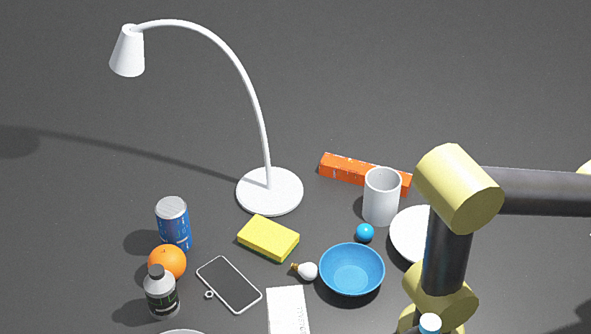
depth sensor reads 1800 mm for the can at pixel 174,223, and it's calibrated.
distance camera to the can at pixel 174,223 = 1800 mm
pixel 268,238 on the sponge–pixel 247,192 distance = 208 mm
